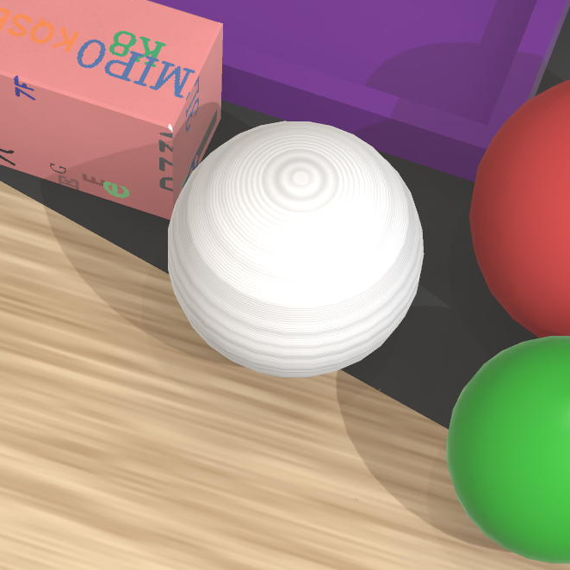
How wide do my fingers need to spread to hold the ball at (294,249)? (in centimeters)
6.5cm
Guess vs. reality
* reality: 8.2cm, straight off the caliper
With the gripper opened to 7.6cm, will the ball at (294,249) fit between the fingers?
no
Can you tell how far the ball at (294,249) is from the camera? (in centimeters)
70.8cm
